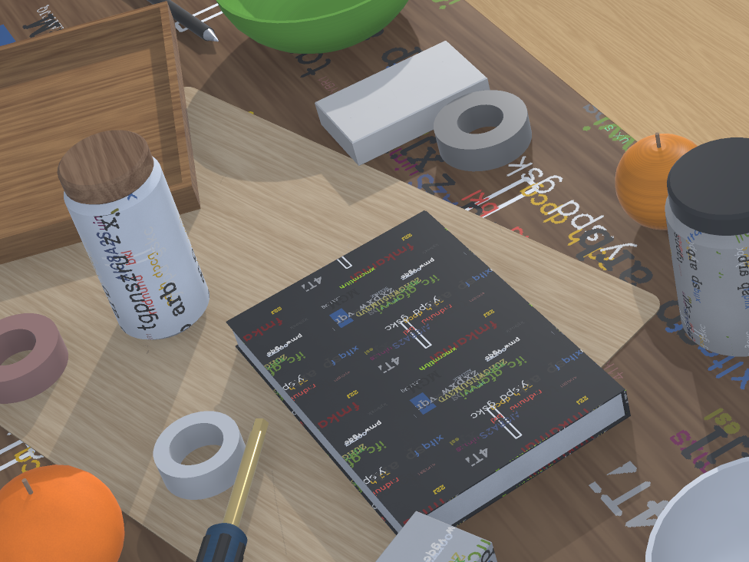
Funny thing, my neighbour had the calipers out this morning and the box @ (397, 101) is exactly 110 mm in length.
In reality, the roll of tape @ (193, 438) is 49 mm wide.
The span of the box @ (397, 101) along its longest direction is 110 mm.
